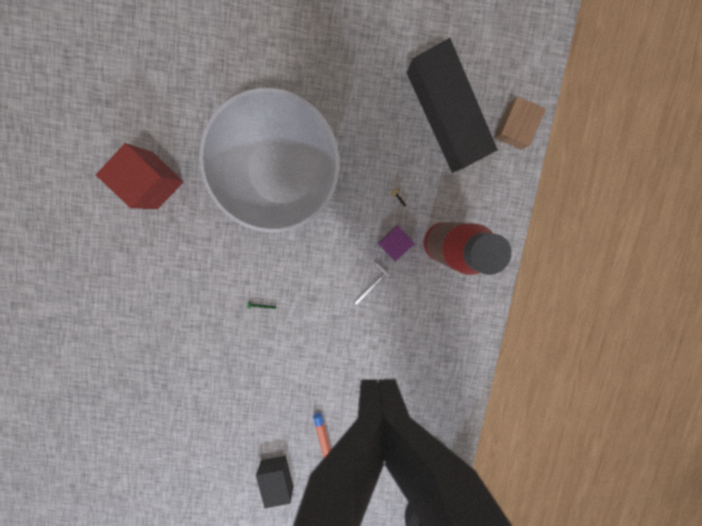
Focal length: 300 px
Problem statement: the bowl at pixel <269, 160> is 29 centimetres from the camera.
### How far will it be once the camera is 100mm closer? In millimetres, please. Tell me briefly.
Going by the figure you gave, it's 190mm.

